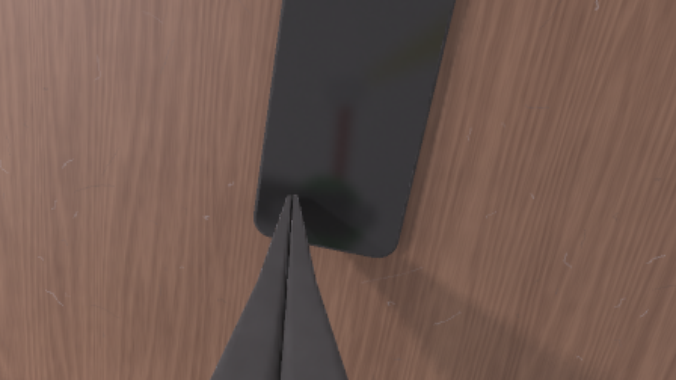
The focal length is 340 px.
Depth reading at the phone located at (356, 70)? 159 millimeters
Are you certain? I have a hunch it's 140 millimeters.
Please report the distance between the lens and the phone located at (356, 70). 159 millimeters
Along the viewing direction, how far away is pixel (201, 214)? 189 millimeters
